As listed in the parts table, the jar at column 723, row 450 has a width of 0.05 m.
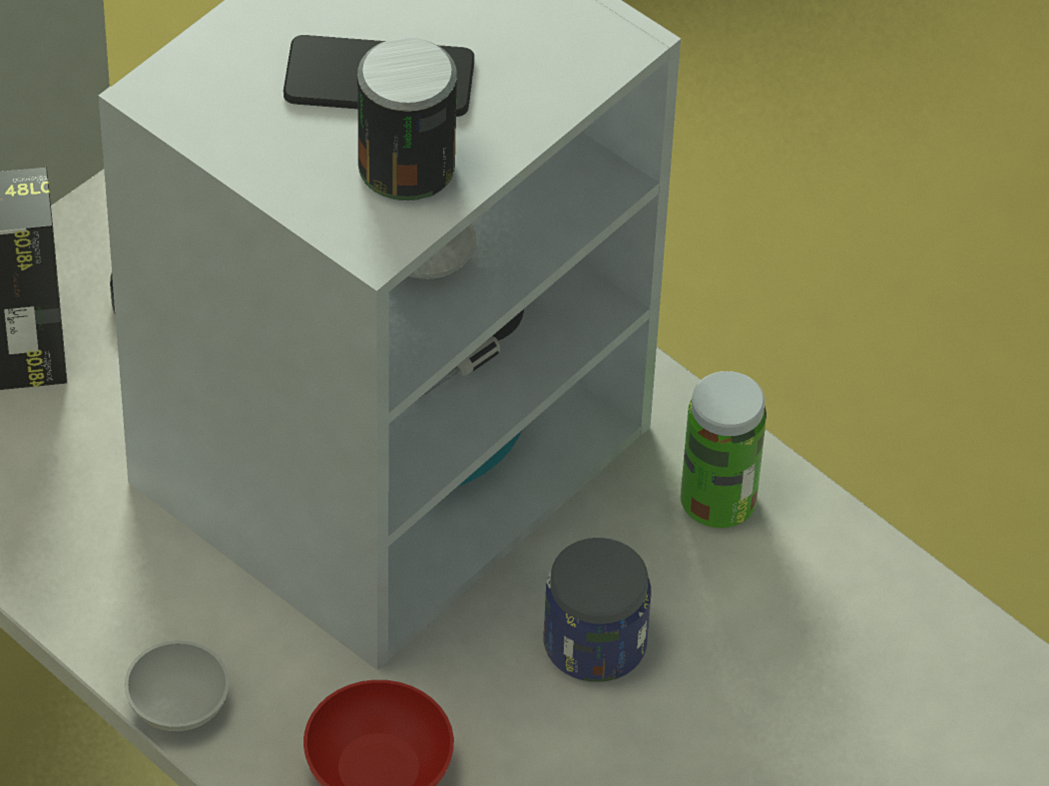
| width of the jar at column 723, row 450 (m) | 0.05 |
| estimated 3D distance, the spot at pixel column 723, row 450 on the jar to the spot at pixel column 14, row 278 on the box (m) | 0.48 |
